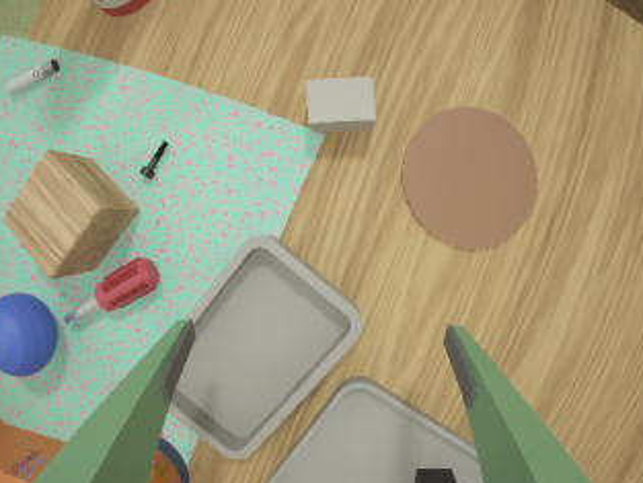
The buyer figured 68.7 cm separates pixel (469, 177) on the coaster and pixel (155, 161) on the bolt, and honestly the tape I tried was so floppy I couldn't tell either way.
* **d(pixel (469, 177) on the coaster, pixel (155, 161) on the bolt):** 18.8 cm.
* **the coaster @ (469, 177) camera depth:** 24.8 cm.
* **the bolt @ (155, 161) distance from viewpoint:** 25.3 cm.
